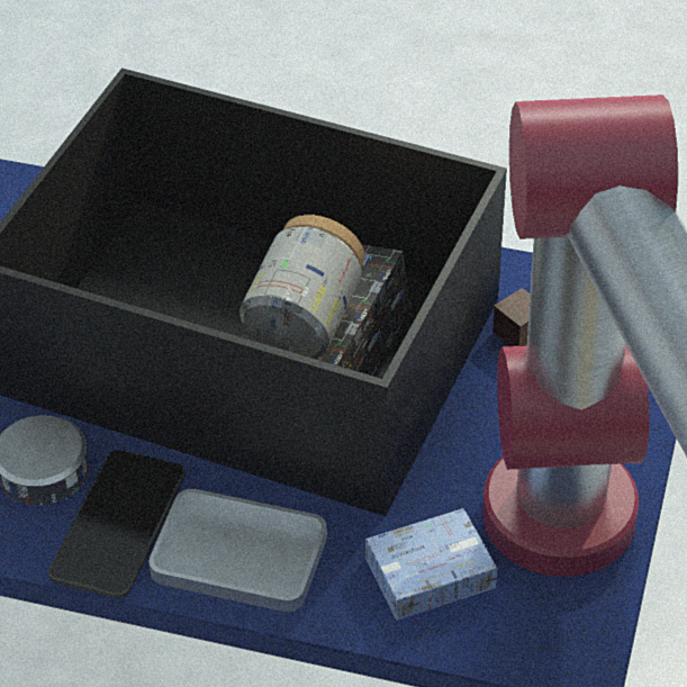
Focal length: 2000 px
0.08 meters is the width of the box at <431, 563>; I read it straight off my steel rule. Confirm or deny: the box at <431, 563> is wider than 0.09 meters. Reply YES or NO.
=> NO
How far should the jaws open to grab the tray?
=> approx. 0.12 meters
